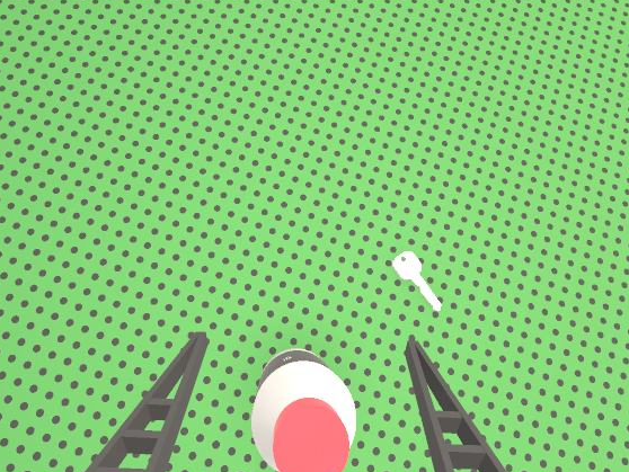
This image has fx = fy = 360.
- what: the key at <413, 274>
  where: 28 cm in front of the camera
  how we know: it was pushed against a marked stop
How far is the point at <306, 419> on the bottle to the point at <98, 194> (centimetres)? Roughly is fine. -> 23 cm
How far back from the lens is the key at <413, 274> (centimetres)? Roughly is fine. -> 28 cm
